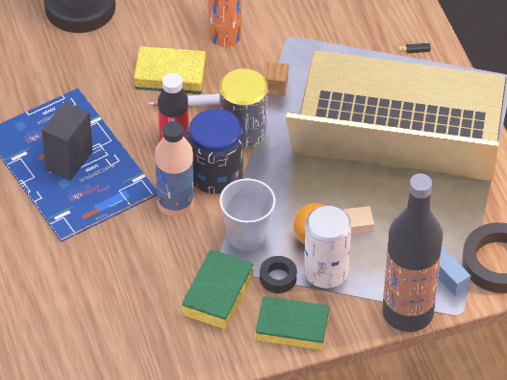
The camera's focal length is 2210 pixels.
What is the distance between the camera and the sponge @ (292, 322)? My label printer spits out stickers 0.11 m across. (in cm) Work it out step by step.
Real size ≈ 6.9 cm
Edges: (289, 345), (295, 300)
Apparent size = sqrt((295 - 289)^2 + (345 - 300)^2) = 45 px
Distance = focal length * real size / apparent size = 2210 * 6.9 / 45 = 338.9 cm
